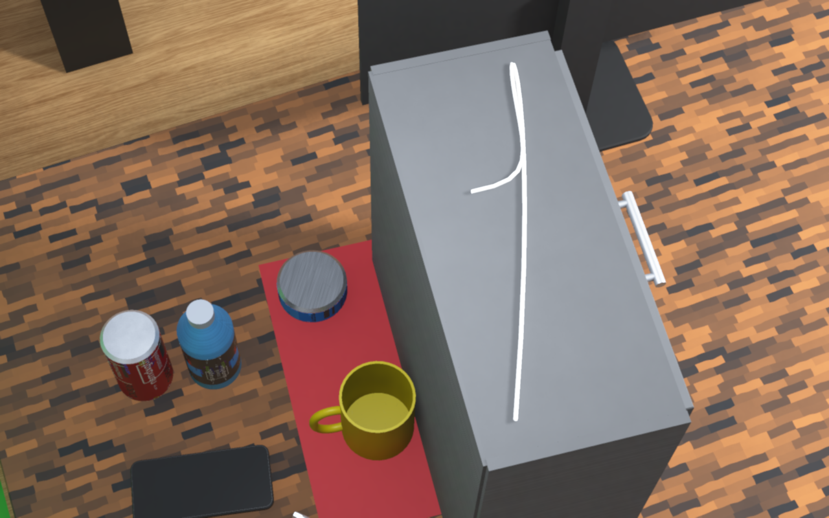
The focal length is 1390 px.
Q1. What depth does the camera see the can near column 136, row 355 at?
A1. 153 cm.

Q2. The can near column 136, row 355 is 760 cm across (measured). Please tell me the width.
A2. Roughly 6 cm. The 760 cm figure must have the wrong number or unit.

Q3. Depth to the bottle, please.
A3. 155 cm.

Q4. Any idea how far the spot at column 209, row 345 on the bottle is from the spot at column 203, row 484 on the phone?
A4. 17 cm.

